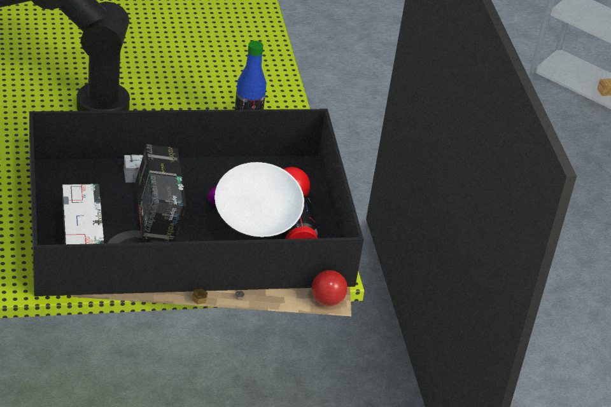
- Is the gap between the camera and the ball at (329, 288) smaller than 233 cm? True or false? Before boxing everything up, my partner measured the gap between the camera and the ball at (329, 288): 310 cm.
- false
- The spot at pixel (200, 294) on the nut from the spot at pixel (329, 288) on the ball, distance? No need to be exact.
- 27 cm
